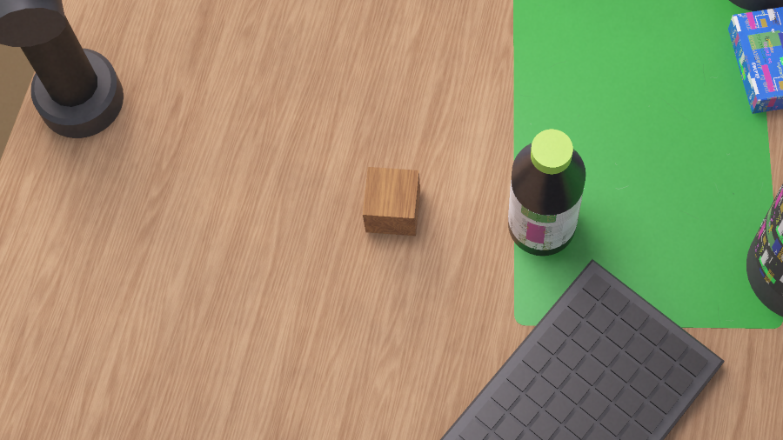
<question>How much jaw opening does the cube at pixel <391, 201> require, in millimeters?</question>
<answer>43 mm</answer>
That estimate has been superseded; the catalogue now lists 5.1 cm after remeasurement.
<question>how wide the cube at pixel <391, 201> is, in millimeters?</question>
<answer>51 mm</answer>
